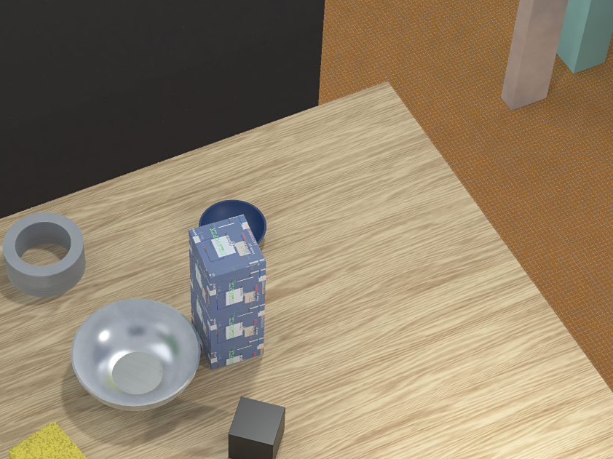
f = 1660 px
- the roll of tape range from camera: 2.28 m
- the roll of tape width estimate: 0.11 m
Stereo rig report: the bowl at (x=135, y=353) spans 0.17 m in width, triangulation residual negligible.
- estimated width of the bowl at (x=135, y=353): 0.17 m
